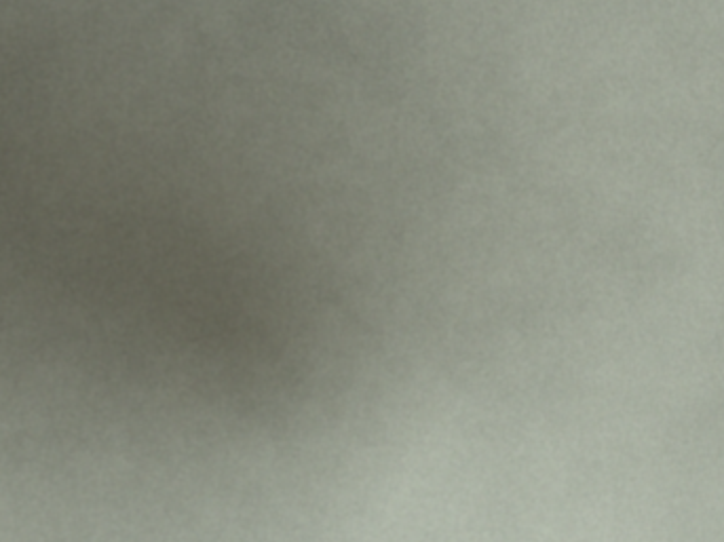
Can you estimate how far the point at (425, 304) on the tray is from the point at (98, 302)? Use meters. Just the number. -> 0.045
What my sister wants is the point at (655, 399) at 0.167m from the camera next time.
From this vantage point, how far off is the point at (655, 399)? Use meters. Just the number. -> 0.176
